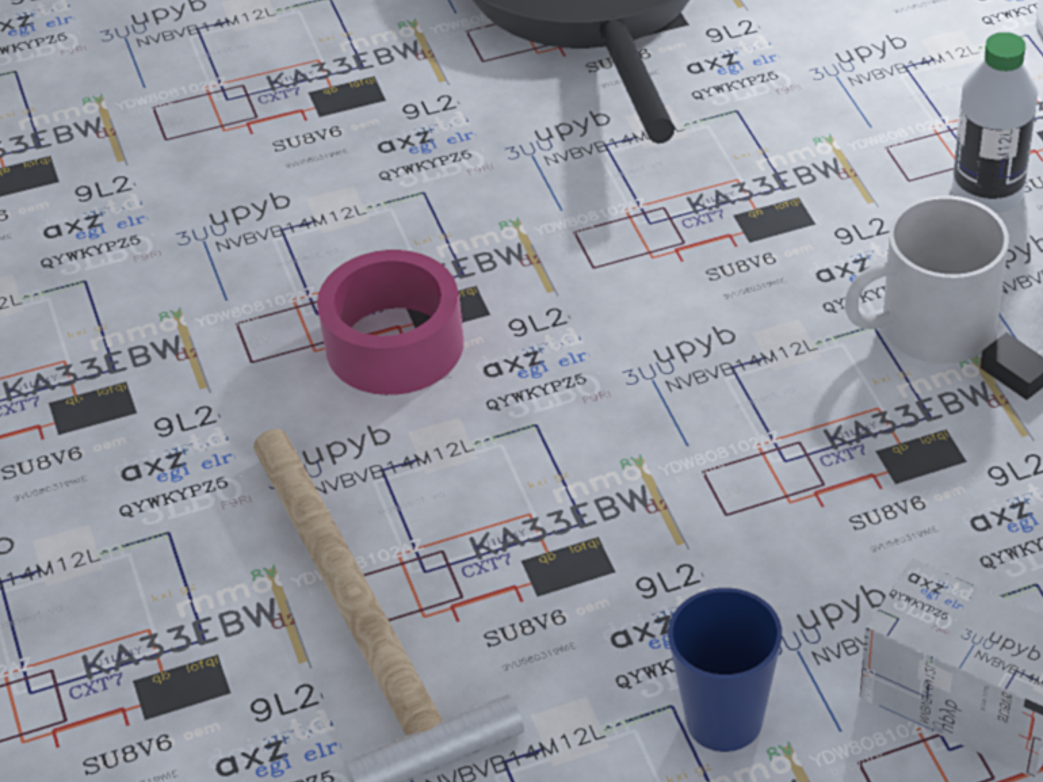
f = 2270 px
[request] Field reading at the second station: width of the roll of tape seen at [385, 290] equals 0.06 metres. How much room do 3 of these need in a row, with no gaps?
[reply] 0.18 metres.
